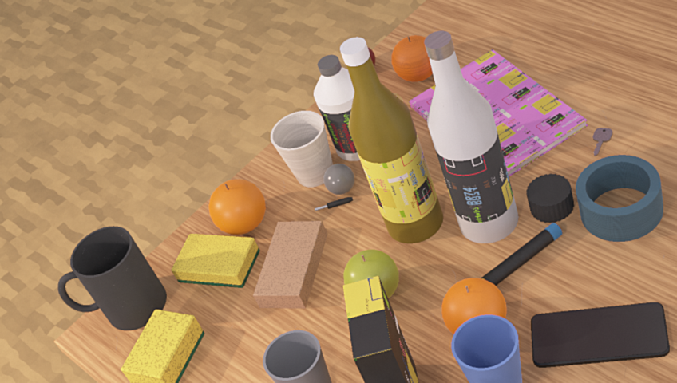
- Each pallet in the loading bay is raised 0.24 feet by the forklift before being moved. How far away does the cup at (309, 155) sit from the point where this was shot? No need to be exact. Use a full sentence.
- The cup at (309, 155) is at a depth of 5 feet.
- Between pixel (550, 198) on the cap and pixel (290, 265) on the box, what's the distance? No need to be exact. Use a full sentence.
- As the crow flies, pixel (550, 198) on the cap to pixel (290, 265) on the box is 1 foot.
